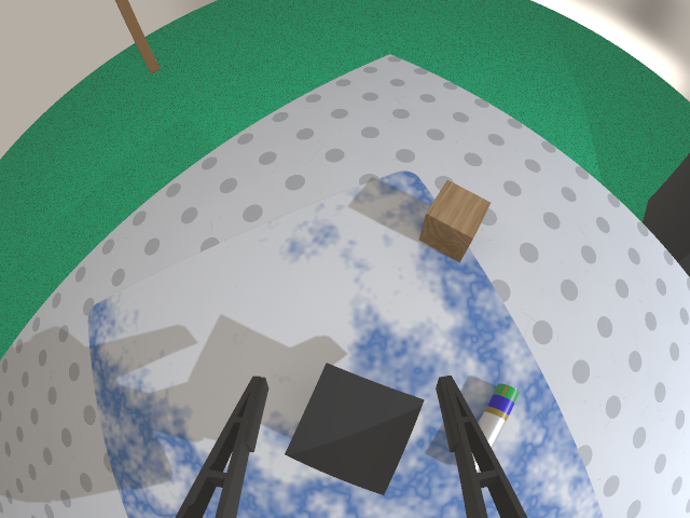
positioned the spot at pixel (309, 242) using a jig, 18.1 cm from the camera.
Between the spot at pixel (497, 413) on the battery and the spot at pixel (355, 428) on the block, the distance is 7 cm.
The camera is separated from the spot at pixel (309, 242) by 18.1 cm.
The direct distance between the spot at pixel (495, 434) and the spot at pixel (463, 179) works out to 15.6 cm.
